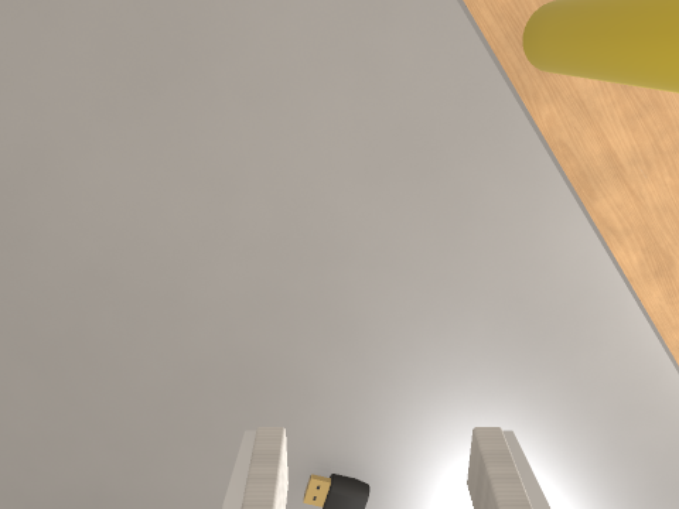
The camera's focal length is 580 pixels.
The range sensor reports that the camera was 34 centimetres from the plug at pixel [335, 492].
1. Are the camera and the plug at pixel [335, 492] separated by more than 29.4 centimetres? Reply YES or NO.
YES
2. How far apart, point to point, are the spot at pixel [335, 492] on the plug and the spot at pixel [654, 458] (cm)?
19.2 centimetres
